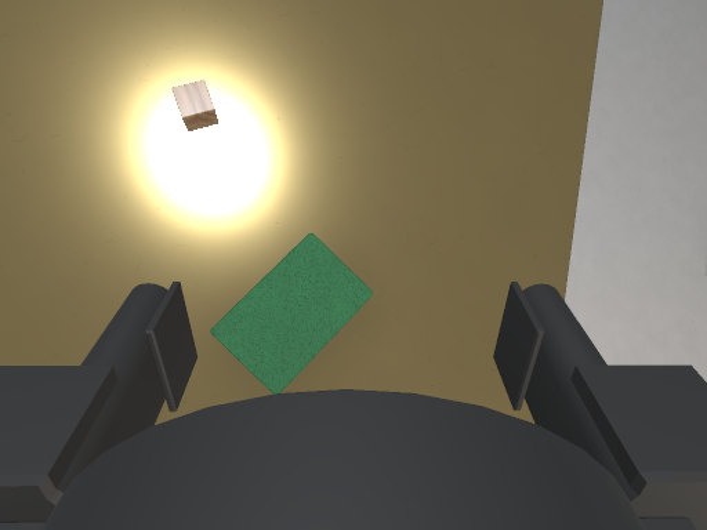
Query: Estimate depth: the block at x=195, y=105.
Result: 37.7 cm
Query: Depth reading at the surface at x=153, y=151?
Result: 39.4 cm
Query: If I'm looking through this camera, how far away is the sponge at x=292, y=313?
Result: 36.5 cm
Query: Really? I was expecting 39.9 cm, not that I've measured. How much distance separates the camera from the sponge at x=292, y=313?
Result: 36.5 cm
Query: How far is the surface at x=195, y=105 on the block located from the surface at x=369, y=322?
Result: 23.5 cm
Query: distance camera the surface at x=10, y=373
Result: 7.7 cm
